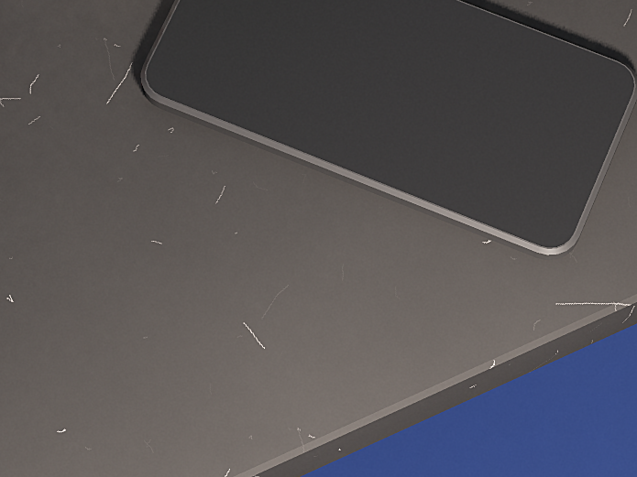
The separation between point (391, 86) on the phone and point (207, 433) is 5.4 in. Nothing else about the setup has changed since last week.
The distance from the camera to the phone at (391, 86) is 38.6 in.
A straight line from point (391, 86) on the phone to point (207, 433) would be 5.4 in long.
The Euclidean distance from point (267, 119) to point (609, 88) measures 4.7 in.
